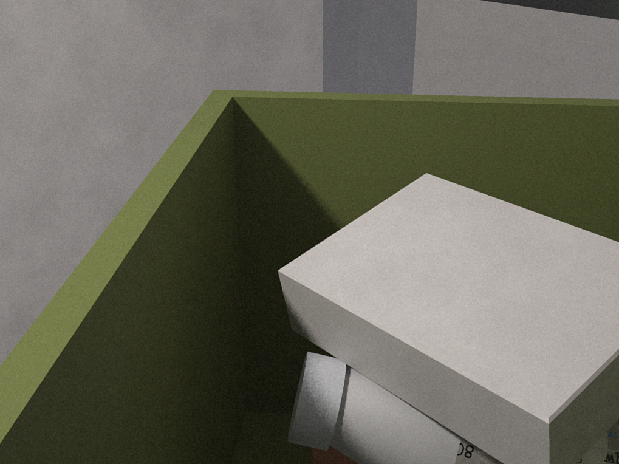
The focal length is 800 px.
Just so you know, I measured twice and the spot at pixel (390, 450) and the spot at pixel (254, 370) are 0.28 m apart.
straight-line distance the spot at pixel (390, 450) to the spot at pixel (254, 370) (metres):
0.28
